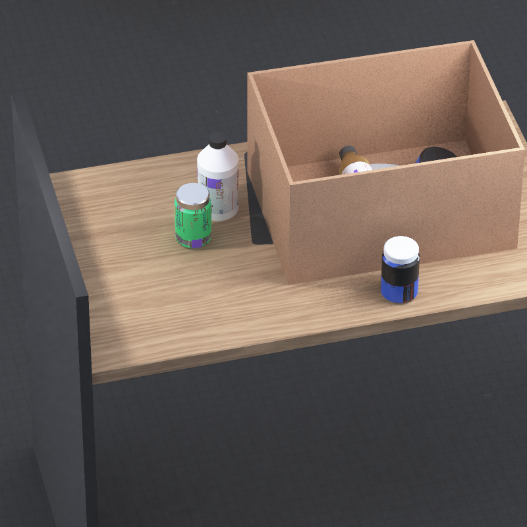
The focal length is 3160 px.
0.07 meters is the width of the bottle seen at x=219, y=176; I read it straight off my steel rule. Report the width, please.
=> 0.07 meters.
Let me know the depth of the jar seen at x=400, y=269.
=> 5.38 meters.
